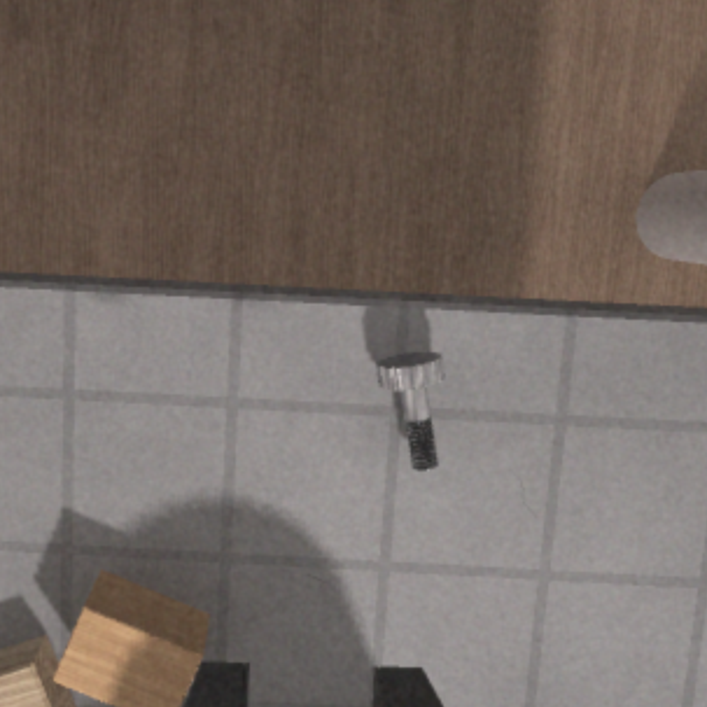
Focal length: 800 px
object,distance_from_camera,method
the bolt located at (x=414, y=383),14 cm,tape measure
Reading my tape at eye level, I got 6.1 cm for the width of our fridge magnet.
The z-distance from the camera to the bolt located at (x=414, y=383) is 14 cm.
